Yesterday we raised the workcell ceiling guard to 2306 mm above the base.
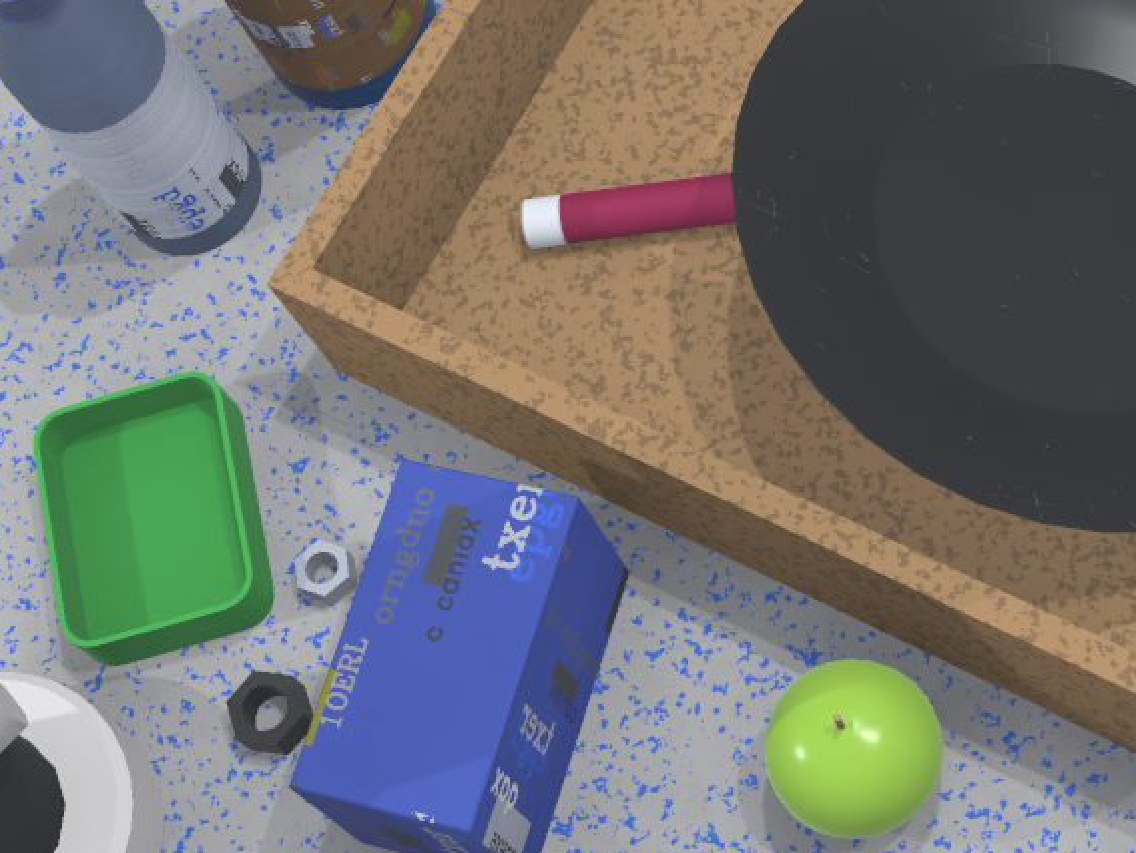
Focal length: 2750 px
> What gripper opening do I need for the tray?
Approximately 80 mm
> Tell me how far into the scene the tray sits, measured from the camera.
Approximately 1014 mm
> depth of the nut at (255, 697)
Approximately 981 mm
